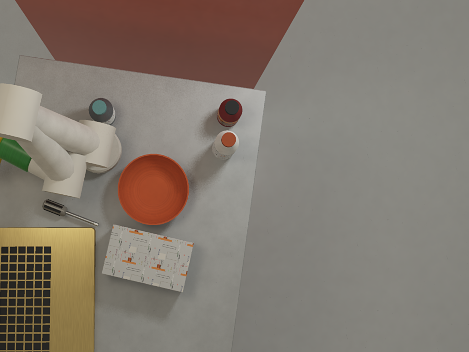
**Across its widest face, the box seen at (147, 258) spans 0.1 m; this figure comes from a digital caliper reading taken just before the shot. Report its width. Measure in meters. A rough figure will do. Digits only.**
0.1

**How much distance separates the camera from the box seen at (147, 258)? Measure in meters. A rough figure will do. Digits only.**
1.4

